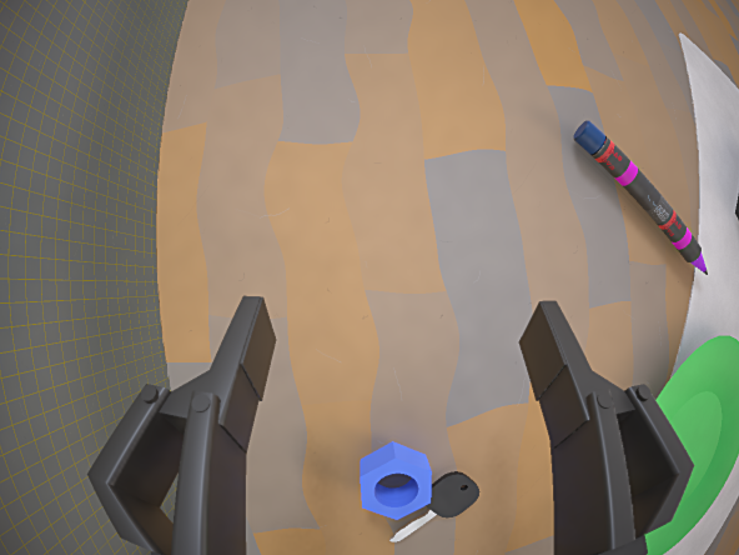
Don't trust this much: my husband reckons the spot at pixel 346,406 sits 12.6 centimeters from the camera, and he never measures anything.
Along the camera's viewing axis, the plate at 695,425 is 14.5 centimeters out.
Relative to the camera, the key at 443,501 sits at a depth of 14.5 centimeters.
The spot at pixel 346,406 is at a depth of 14.8 centimeters.
